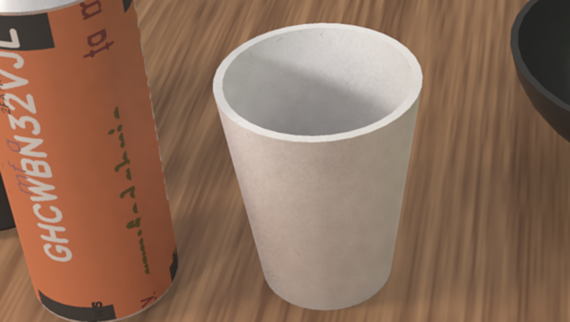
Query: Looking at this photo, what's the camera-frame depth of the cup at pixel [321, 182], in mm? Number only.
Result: 345
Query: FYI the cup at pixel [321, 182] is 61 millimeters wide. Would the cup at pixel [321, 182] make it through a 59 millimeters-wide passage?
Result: no
